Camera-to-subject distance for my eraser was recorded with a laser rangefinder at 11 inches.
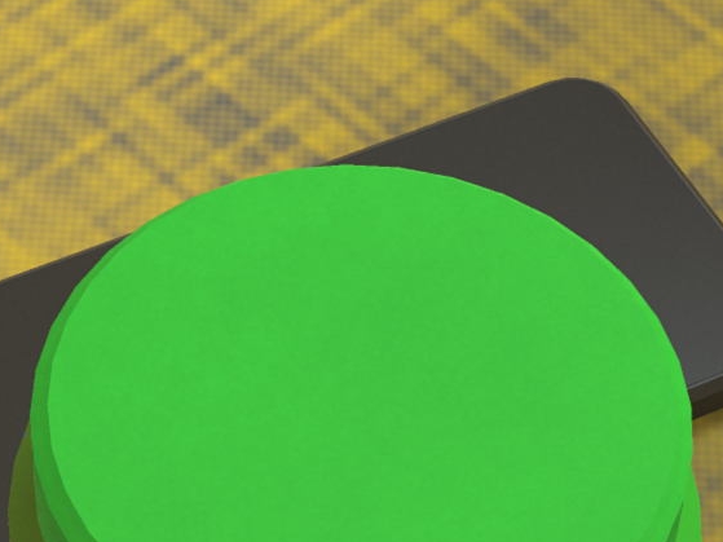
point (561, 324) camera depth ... 14 inches
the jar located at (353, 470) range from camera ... 14 inches
